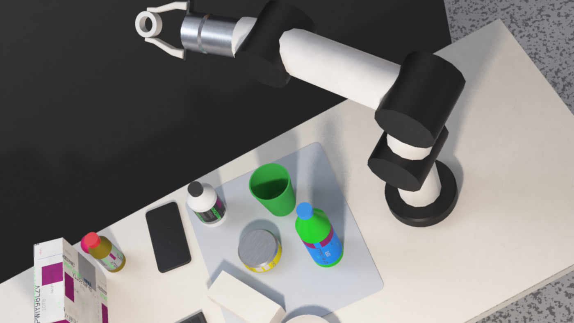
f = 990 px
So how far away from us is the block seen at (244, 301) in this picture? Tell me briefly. Approximately 193 centimetres.
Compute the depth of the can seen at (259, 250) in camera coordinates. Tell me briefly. Looks like 198 centimetres.
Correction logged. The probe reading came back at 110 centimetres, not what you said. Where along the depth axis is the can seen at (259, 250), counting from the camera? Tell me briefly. Depth: 110 centimetres.
